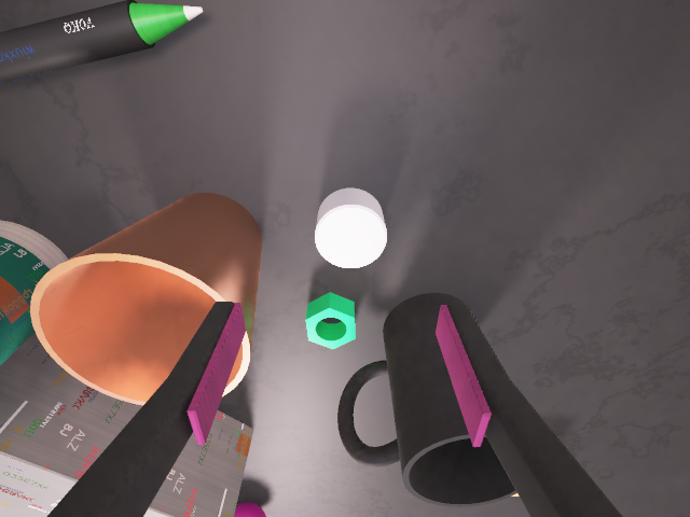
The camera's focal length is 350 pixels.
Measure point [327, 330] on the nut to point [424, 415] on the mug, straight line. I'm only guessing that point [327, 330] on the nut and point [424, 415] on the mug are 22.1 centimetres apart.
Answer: Approx. 9.6 centimetres
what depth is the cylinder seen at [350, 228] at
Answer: Approx. 18.5 centimetres
